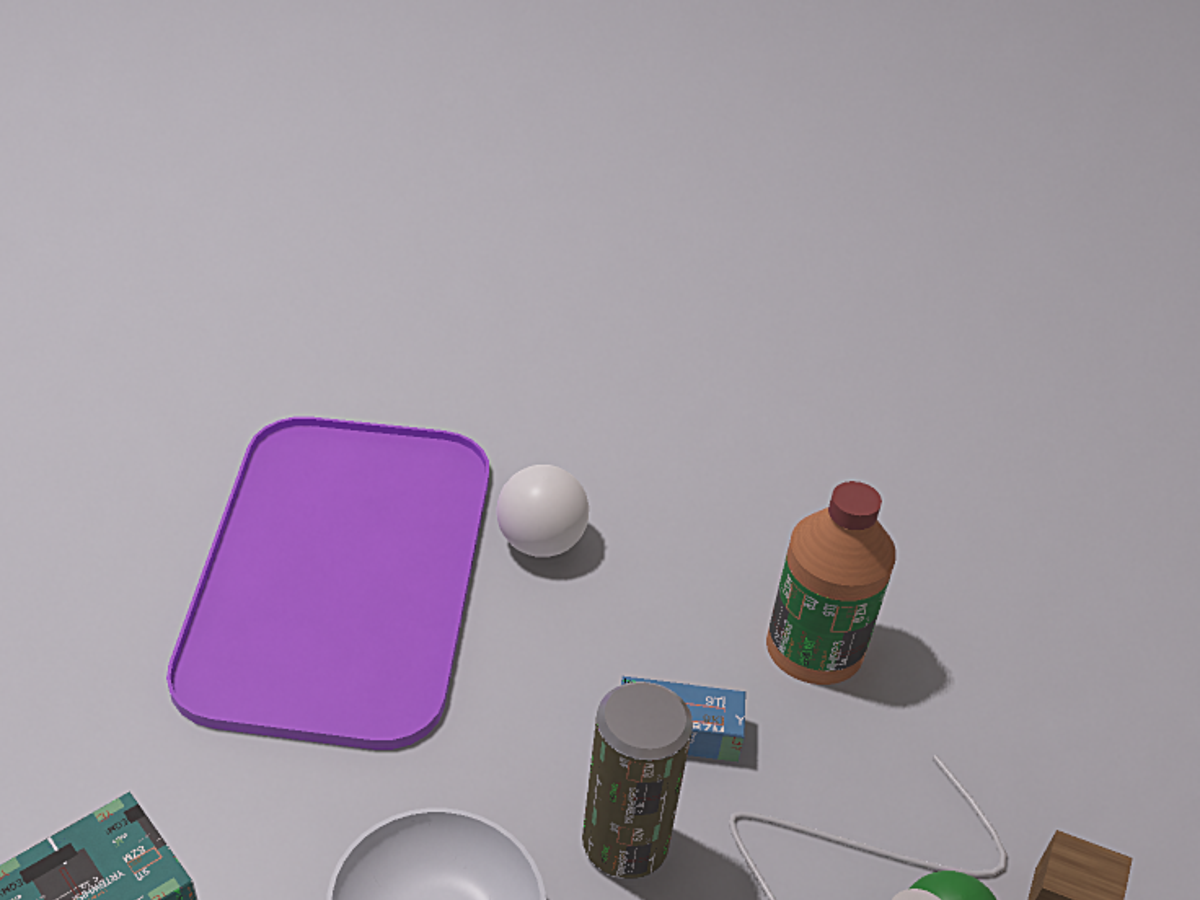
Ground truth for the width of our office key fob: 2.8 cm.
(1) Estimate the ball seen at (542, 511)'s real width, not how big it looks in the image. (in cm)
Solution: 6.3 cm
